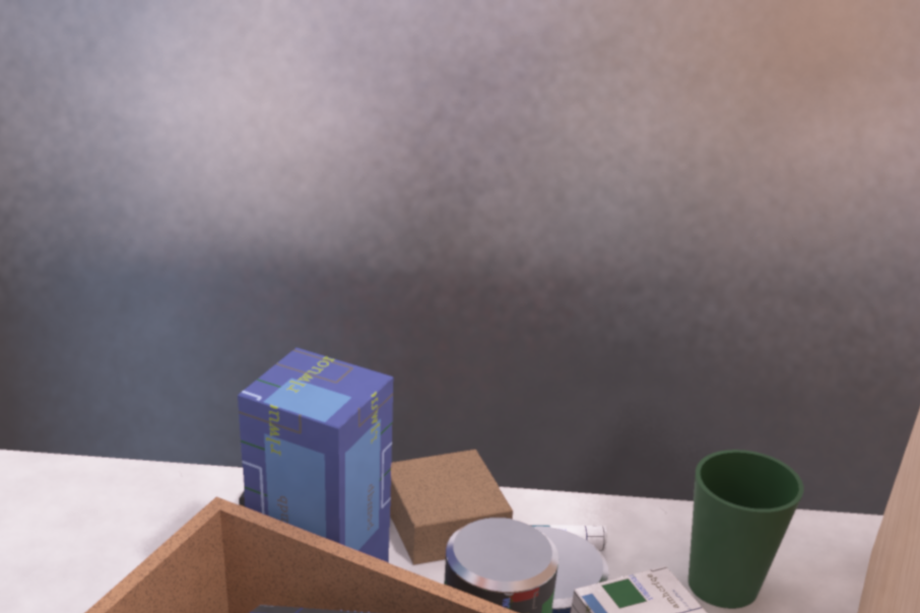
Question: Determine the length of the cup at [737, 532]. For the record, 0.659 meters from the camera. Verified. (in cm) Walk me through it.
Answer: Distance = 65.9 cm (from the question)
Edge pixels: (740, 607), (751, 452)
Span in the image = √((751 - 740)² + (607 - 452)²) = 155 px
Focal length ≈ 1170 px
Real span = distance · span in the image / focal length = 65.9 · 155 / 1170 = 8.7 cm
